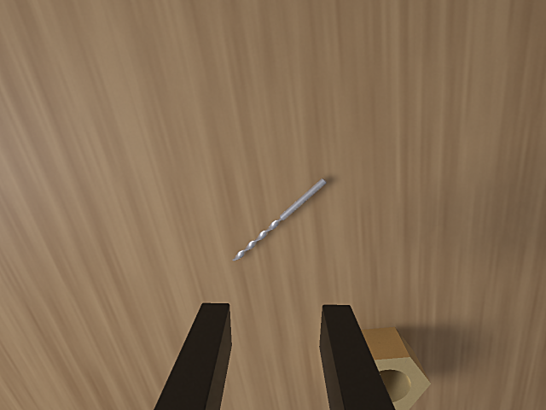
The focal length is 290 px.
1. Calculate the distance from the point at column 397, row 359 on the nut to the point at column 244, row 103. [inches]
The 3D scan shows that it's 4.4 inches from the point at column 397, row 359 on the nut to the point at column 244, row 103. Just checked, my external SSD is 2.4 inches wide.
4.4
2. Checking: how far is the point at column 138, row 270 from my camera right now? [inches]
4.8
